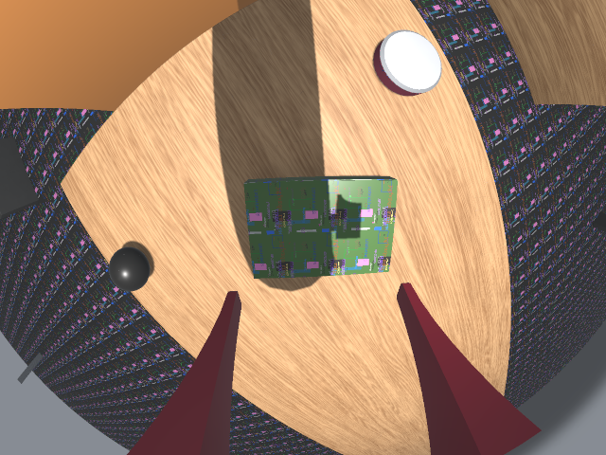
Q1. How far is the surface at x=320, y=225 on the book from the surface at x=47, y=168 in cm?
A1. 155.7 centimeters

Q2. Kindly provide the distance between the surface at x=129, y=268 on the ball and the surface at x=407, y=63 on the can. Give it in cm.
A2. 44 centimeters

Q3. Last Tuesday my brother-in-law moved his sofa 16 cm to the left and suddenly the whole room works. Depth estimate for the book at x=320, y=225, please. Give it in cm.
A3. 29.9 centimeters

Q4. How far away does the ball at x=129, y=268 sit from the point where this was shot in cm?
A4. 28.2 centimeters

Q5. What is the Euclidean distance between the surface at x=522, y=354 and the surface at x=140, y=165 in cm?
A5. 291.3 centimeters

